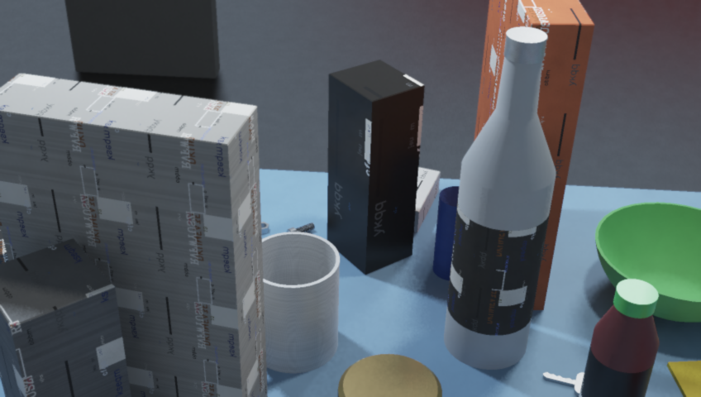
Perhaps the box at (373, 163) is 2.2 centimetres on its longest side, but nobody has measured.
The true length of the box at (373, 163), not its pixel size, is 21.2 centimetres.
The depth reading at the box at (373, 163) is 85 centimetres.
